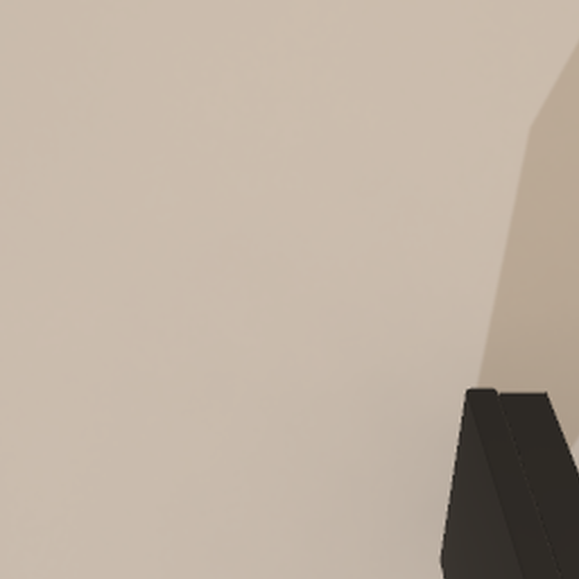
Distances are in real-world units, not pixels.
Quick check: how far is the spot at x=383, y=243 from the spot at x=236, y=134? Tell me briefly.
Straight line: 1.6 cm.
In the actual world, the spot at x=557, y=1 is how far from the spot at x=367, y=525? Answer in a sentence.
My estimate is 4.7 cm.
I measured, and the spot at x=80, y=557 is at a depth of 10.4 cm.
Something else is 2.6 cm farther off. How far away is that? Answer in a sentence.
Going by the figure you gave, it's 13 cm.
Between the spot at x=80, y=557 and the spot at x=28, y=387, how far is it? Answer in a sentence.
I get 1.6 cm.
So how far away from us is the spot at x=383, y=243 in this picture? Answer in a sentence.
It's 9.9 cm away.
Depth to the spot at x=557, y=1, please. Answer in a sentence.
It's 9.6 cm away.
